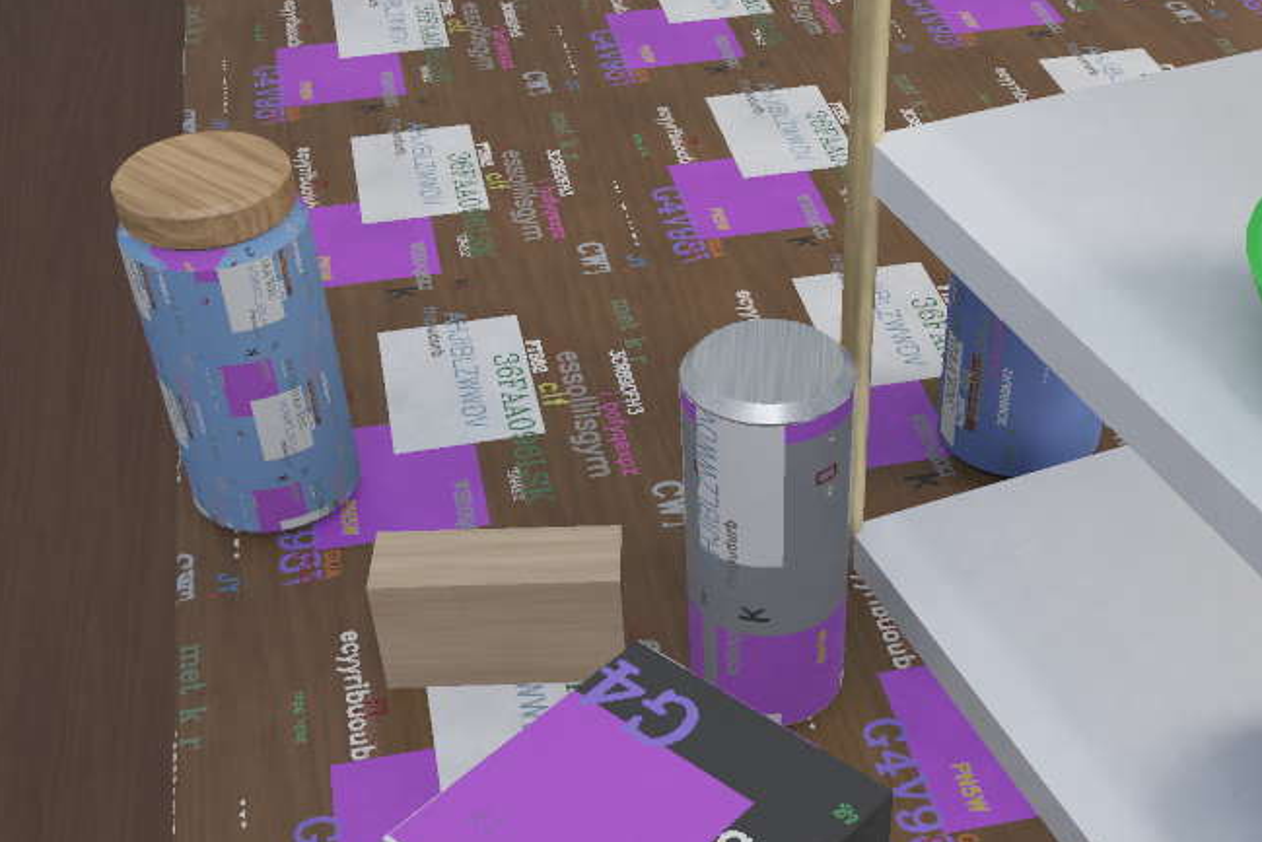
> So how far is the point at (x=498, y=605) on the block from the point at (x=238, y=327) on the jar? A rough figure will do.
14 cm
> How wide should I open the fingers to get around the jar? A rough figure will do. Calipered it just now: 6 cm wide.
6 cm
